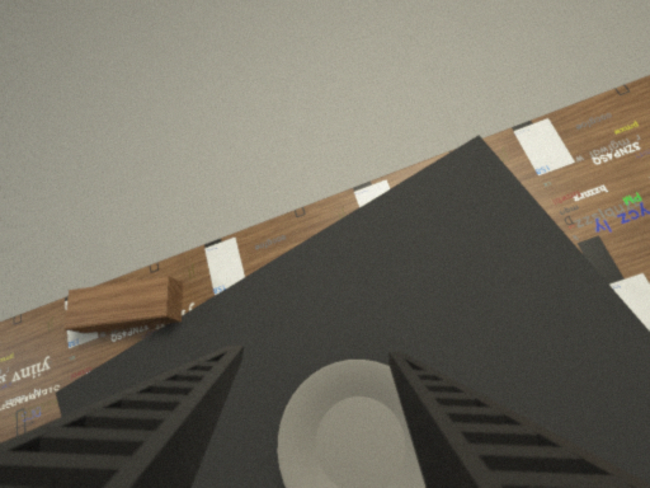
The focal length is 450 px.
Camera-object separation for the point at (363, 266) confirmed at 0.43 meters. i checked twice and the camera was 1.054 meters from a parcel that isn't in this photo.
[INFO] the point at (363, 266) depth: 0.43 meters
